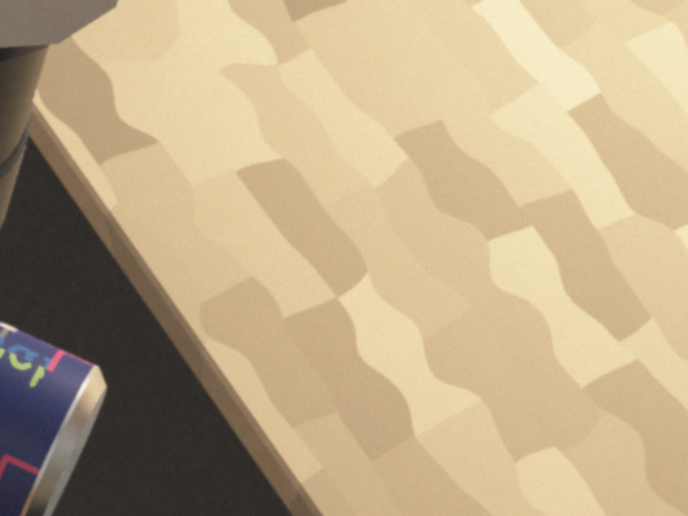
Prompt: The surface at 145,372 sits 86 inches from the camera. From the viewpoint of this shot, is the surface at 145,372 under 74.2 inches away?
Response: No

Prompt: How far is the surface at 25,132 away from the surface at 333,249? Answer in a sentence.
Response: The straight-line distance between the surface at 25,132 and the surface at 333,249 is 17 inches.

